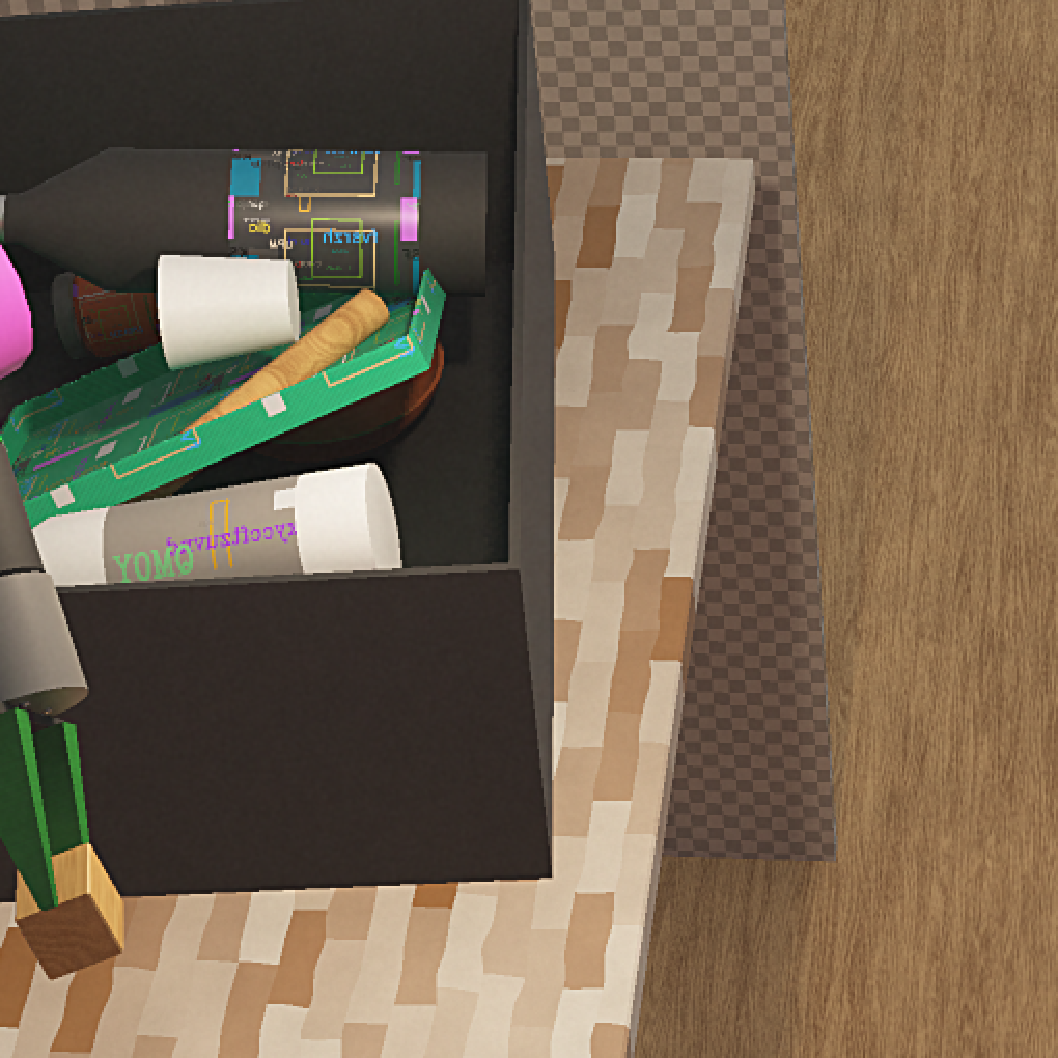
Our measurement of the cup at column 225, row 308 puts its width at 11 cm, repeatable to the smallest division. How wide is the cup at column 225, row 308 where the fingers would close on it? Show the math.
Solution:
Physical size = 11.0 cm (from the question)
Answer: 11.0 cm
